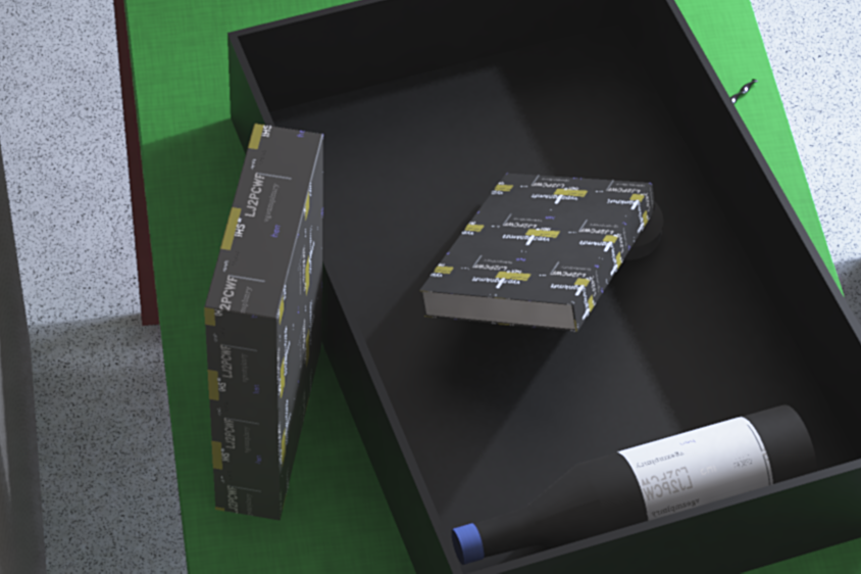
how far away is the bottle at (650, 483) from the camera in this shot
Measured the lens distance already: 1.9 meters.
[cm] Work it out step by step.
Depth = 190.0 cm (your figure)
Answer: 190.0 cm
